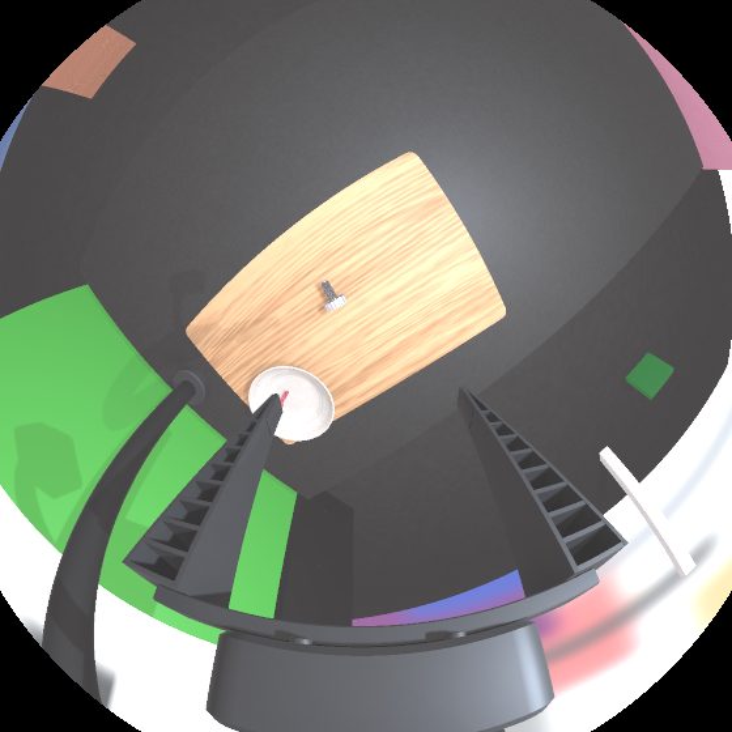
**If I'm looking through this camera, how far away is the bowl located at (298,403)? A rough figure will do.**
21 inches

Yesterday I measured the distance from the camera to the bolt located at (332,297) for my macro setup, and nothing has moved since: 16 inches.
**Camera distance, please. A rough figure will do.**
16 inches

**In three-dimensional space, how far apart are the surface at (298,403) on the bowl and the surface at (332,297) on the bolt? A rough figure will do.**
9 inches

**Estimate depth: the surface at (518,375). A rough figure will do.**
51 inches

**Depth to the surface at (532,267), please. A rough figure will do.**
16 inches

